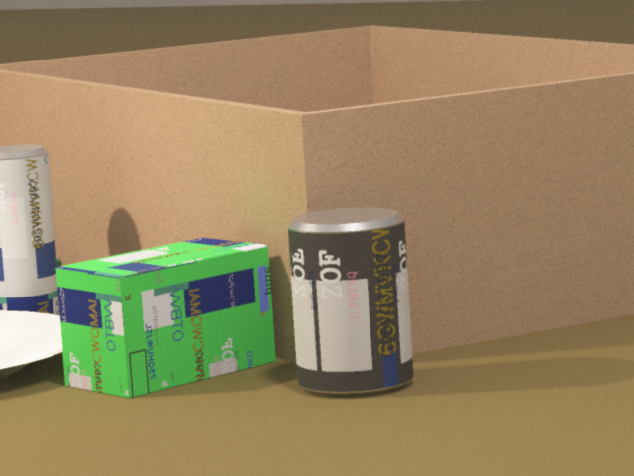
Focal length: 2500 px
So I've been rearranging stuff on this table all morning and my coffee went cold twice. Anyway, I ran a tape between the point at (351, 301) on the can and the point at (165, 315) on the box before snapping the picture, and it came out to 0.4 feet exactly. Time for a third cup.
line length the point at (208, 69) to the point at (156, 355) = 2 feet.
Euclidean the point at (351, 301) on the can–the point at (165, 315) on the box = 0.4 feet.
